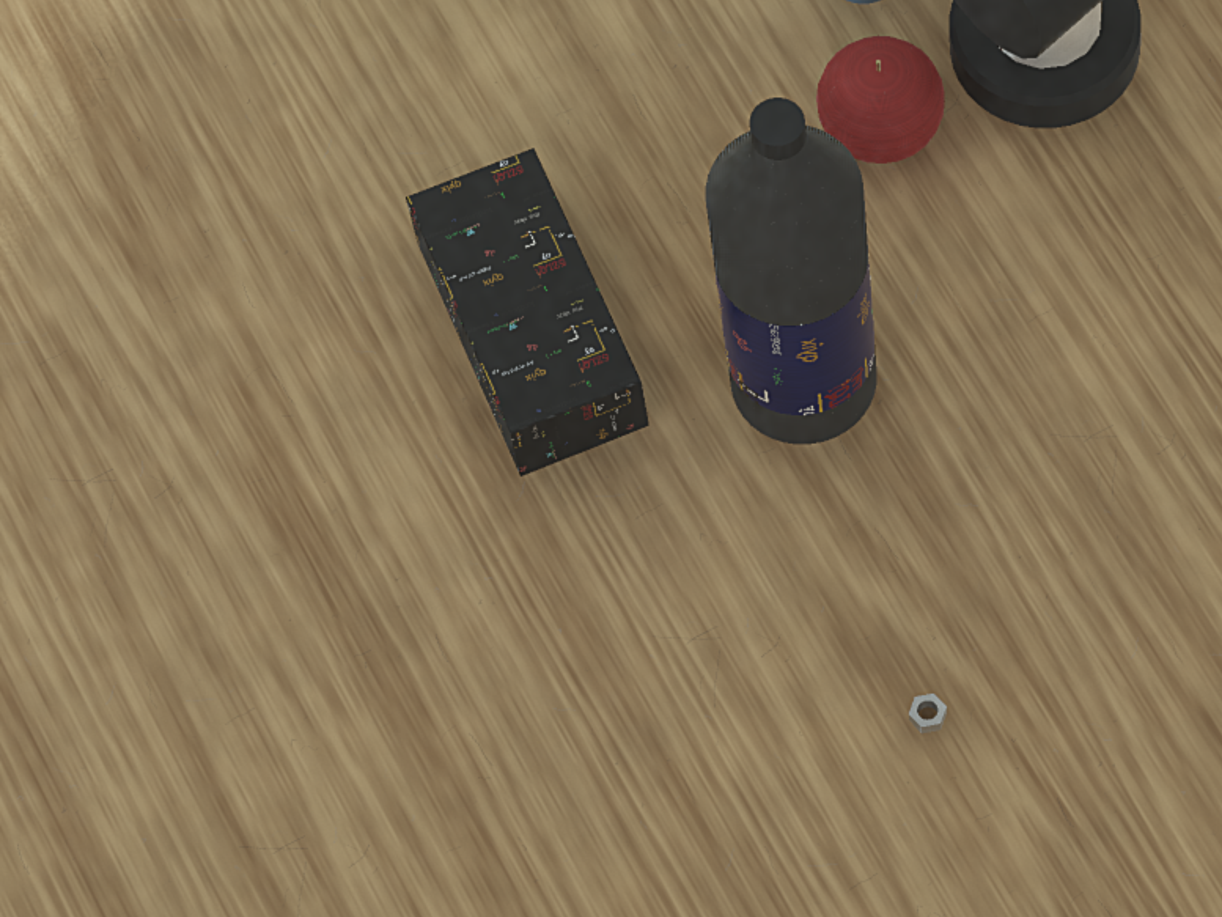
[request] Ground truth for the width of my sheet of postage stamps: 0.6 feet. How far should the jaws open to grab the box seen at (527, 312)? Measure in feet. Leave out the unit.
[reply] 0.3
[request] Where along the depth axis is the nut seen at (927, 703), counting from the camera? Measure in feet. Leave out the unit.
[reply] 8.7
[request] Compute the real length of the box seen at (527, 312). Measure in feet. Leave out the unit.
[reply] 0.6
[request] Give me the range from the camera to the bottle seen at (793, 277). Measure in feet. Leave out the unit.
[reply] 8.3
